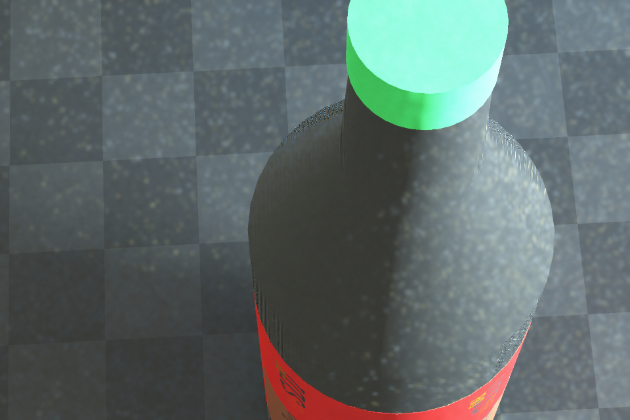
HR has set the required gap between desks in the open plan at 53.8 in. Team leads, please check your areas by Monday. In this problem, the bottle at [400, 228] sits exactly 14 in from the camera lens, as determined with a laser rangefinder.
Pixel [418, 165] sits 12.9 in from the camera.
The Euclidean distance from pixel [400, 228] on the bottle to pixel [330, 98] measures 9.9 in.
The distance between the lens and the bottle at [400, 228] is 14 in.
